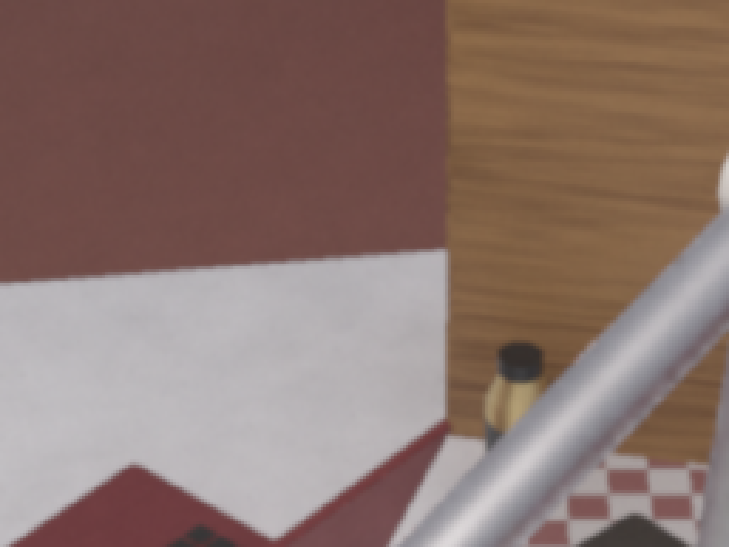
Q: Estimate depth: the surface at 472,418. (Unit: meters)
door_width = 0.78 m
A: Around 2.23 m.
